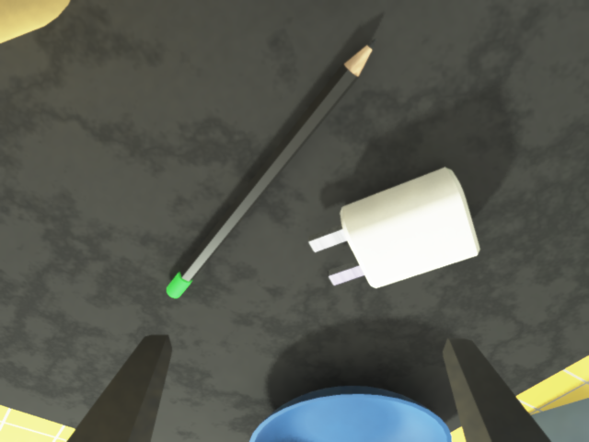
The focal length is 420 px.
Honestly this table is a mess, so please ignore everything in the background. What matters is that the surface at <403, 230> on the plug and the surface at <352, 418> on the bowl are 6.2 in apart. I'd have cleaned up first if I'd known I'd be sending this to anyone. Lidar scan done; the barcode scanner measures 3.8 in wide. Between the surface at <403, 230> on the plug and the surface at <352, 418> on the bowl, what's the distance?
6.2 in
